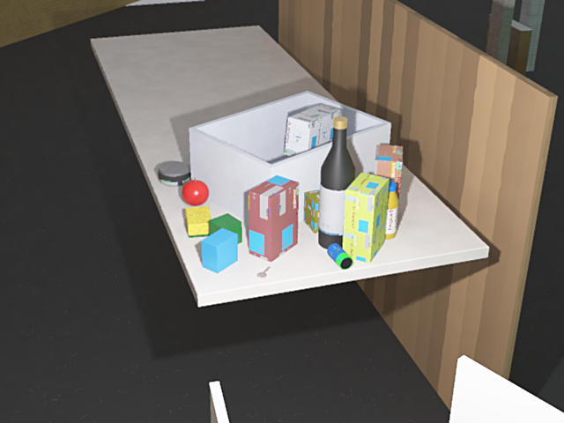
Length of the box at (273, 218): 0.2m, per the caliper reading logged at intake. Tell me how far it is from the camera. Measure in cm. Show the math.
Real span = 20.0 cm (given)
Opposite edges: (273, 176), (273, 260)
Span in the image = 260 − 176 = 84 px
Focal length ≈ 860 px
Distance from the camera = focal length × real span ÷ span in the image = 860 × 20.0 ÷ 84 = 204.8 cm
